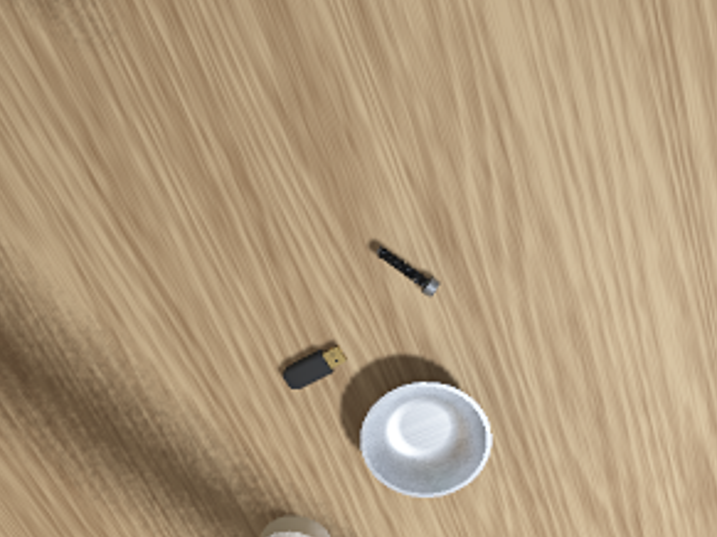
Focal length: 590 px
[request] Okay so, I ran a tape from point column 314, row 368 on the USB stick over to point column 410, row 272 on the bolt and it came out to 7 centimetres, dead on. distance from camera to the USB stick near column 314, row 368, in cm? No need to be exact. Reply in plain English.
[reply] The camera is 30 centimetres from the USB stick near column 314, row 368.
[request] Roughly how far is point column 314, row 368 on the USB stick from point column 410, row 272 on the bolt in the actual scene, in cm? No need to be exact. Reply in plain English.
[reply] 7 centimetres
